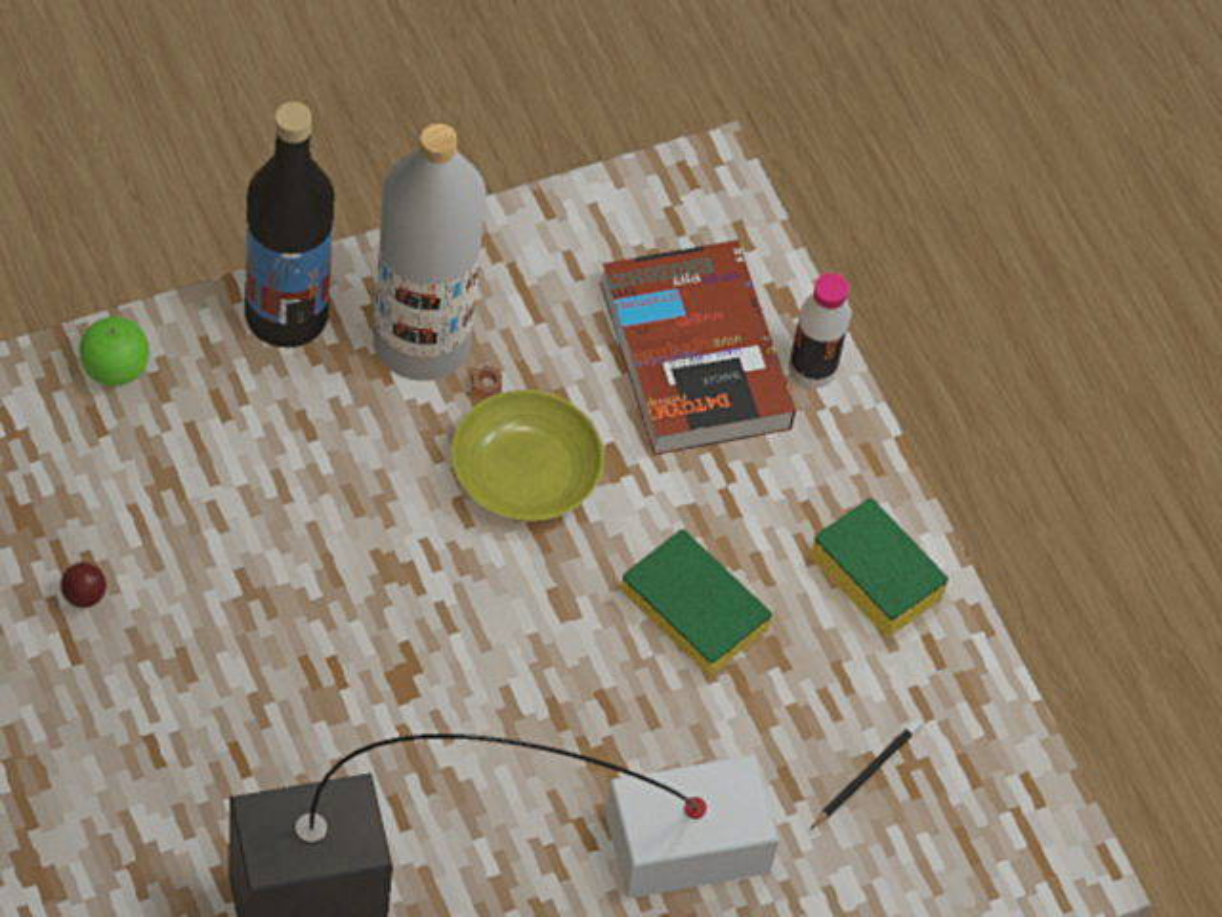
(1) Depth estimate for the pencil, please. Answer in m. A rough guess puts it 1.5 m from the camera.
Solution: Depth: 3.64 m.
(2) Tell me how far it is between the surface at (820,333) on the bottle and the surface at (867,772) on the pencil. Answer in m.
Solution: Straight line: 0.4 m.
